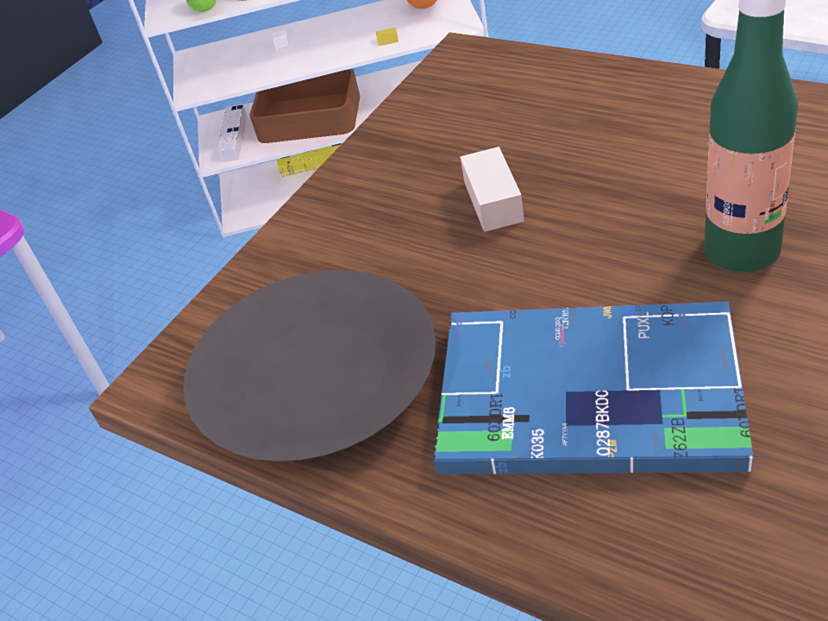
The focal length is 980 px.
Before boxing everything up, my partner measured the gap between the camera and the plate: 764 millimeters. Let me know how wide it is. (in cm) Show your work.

Distance = 76.4 cm, as given
Endpoints: (192, 417), (427, 313)
Apparent size = √((427 - 192)² + (417 - 313)²) = 257 px
True size = distance × apparent size / focal length = 76.4 × 257 / 980 = 20.0 cm
